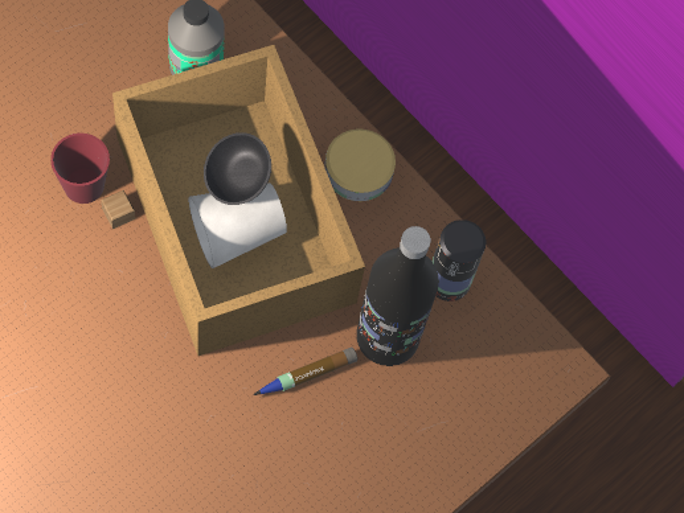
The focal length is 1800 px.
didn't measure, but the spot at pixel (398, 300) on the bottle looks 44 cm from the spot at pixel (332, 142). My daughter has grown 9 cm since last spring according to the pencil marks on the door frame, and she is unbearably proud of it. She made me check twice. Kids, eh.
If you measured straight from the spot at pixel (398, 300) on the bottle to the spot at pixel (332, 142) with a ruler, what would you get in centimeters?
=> 32
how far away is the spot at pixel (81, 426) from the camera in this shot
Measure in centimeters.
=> 207
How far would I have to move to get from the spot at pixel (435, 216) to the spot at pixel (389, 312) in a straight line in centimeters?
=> 27
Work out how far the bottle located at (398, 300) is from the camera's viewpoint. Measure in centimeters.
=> 194
